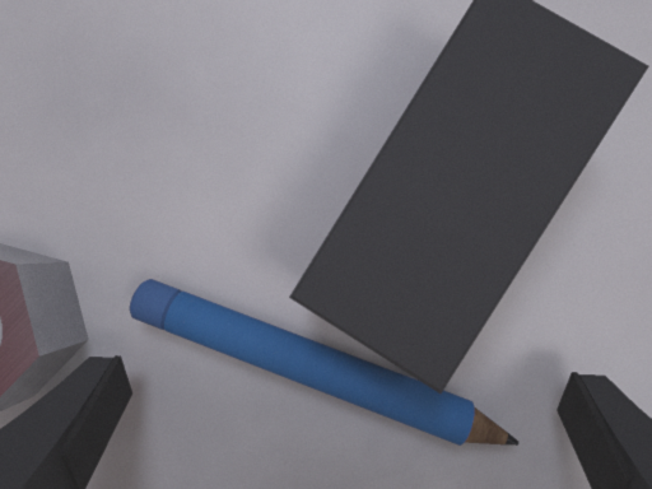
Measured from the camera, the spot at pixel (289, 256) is 12.7 cm away.
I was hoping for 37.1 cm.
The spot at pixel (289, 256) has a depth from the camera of 12.7 cm.
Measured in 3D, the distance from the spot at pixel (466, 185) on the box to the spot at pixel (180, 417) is 9.6 cm.
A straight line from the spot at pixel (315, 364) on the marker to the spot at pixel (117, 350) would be 5.7 cm long.
